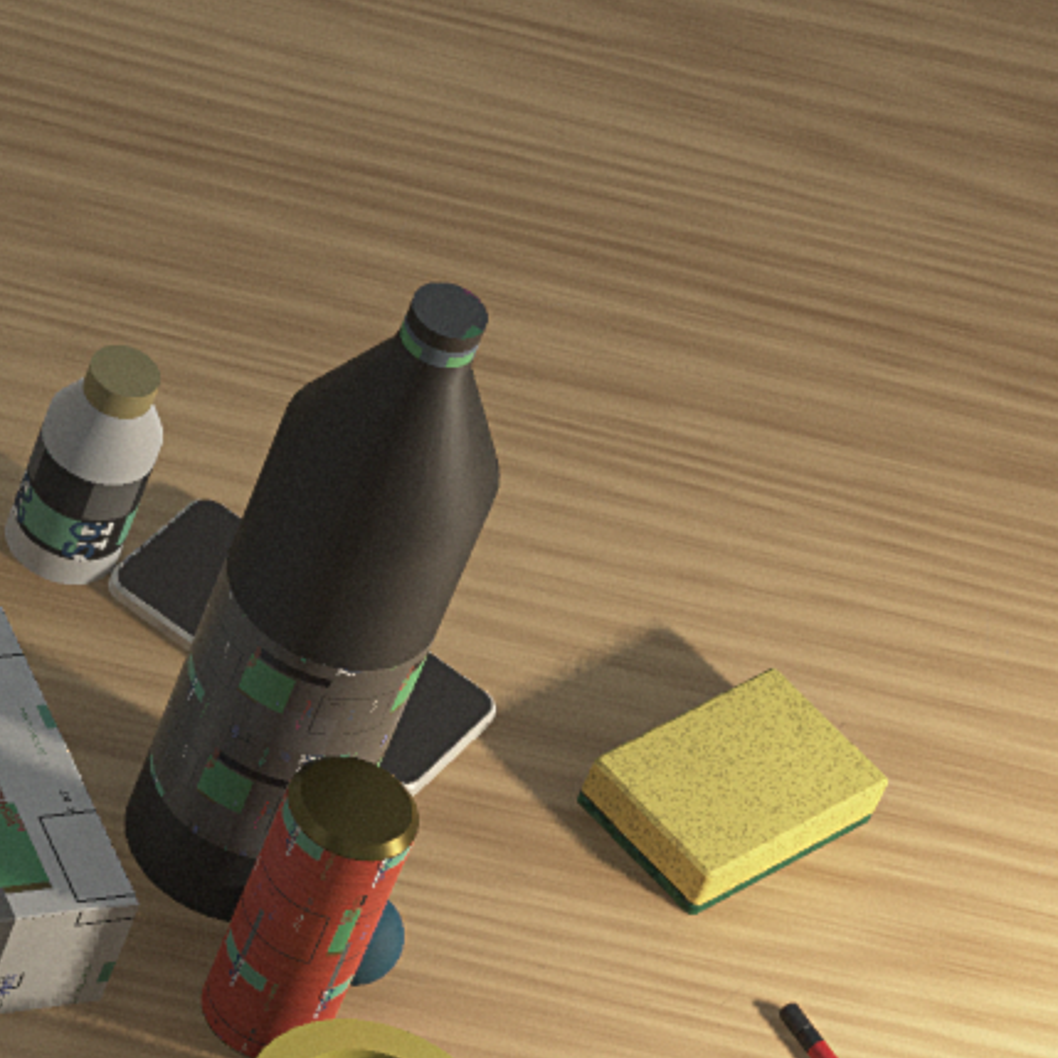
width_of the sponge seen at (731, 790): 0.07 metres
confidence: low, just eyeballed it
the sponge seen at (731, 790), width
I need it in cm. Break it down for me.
Distance from the camera ≈ 294.4 cm
Edge pixels: (689, 710), (776, 871)
Size in pixels = sqrt((776 - 689)^2 + (871 - 710)^2) = 183 px
Focal length ≈ 7060 px
Actual size = distance from the camera * size in pixels / focal length = 294.4 * 183 / 7060 = 7.6 cm
